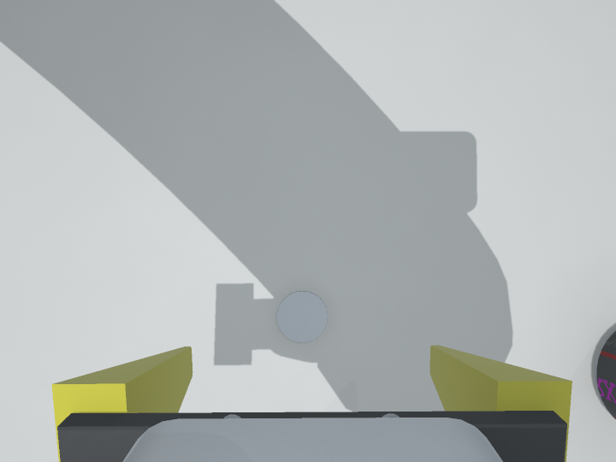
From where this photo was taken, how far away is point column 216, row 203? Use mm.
Approximately 190 millimeters.

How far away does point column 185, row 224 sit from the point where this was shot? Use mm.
Approximately 190 millimeters.

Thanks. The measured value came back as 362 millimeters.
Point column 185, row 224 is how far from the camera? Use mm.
362 millimeters.

